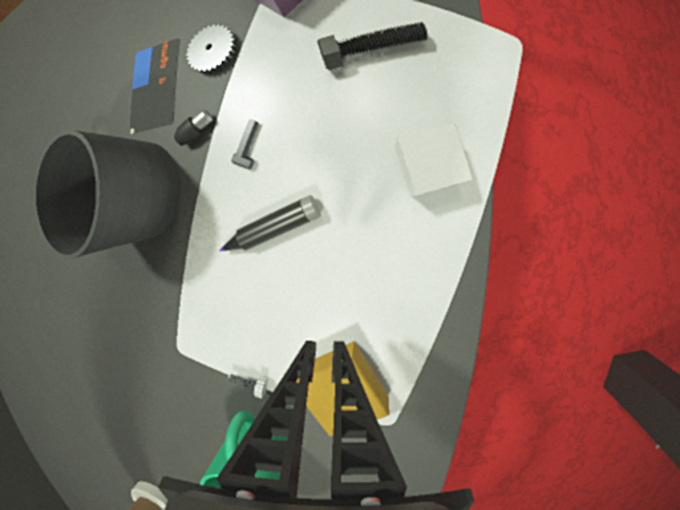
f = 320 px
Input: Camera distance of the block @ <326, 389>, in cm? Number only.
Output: 22.9
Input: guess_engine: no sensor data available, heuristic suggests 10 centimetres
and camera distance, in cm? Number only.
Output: 22.9
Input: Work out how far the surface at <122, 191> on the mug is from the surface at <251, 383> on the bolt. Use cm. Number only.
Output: 18.7
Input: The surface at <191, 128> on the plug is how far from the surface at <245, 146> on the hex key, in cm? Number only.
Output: 4.8
